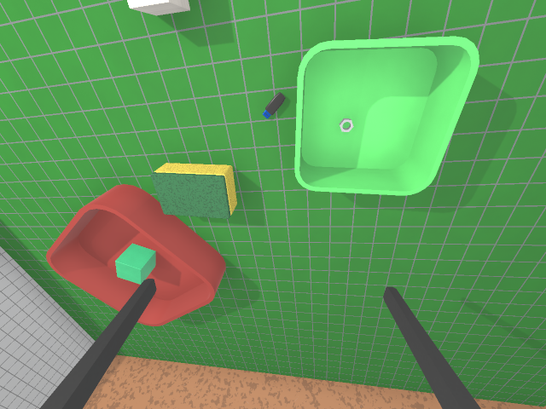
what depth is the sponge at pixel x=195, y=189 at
around 28.6 centimeters
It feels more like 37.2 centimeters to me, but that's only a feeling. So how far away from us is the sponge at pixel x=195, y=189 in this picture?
around 28.6 centimeters
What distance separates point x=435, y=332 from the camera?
around 43 centimeters
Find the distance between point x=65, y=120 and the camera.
around 30.3 centimeters
